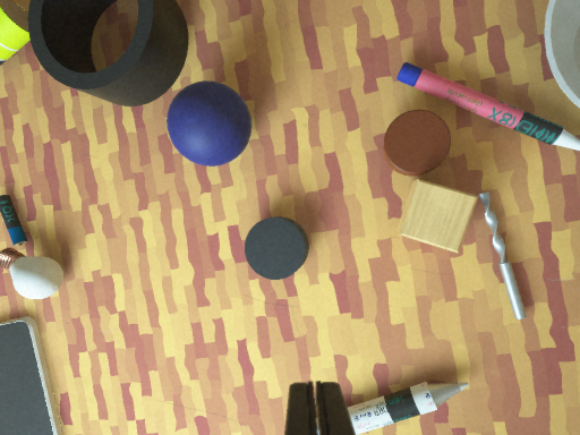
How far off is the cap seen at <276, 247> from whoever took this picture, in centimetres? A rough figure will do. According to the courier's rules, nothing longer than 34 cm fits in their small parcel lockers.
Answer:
roughly 27 cm
